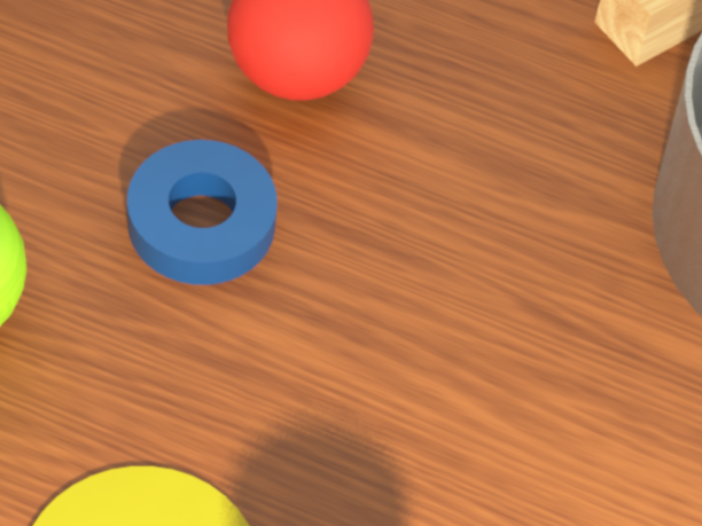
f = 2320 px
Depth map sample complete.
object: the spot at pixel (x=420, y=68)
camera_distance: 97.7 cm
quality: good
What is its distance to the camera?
97.7 cm.

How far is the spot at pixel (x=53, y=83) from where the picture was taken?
95.8 cm.

